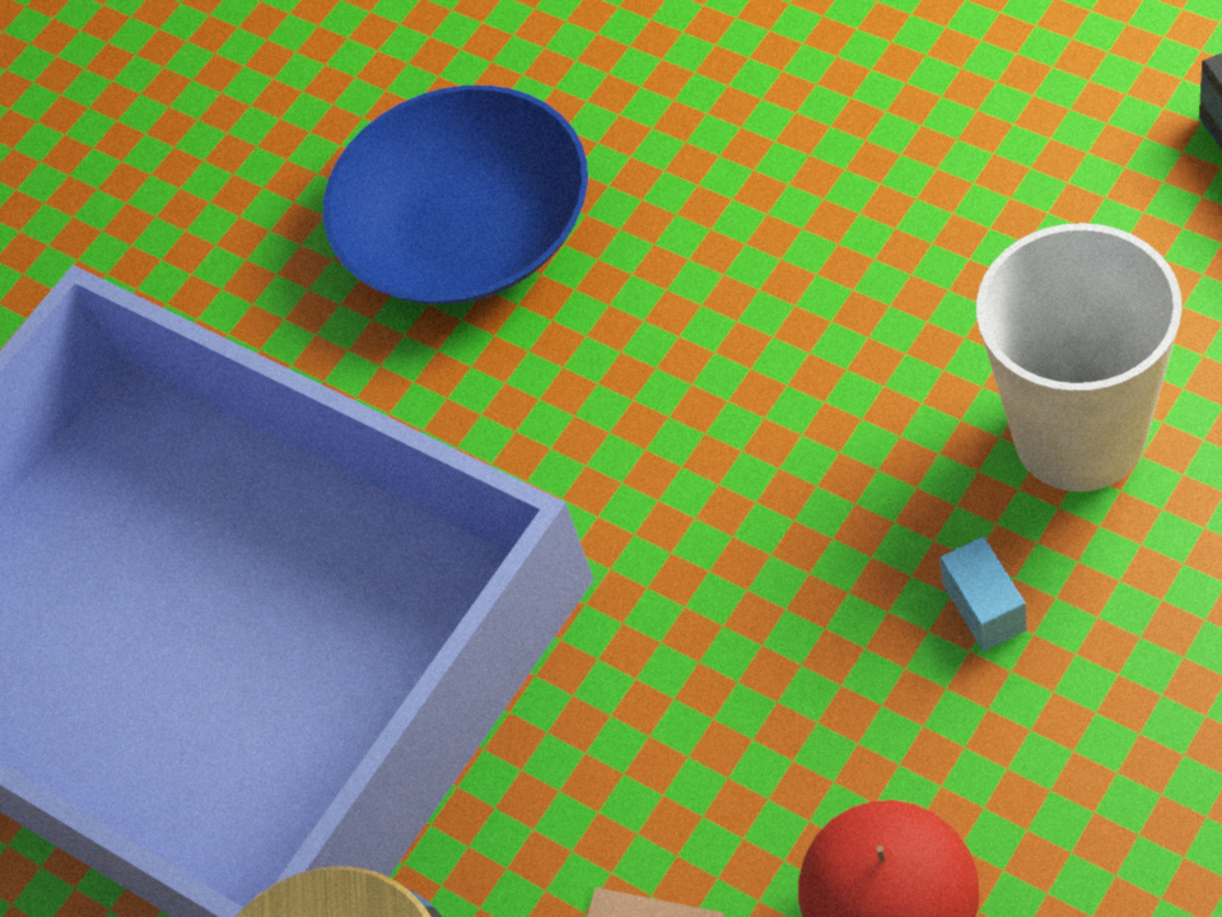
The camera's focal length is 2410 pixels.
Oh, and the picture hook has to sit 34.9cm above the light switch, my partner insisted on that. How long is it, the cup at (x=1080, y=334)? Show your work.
Depth: about 97.0 cm
Edges: (1032, 474), (1101, 225)
Size in pixels = sqrt((1101 - 1032)^2 + (474 - 225)^2) = 258 px
True size = depth * size in pixels / focal length = 97.0 * 258 / 2410 = 10.4 cm
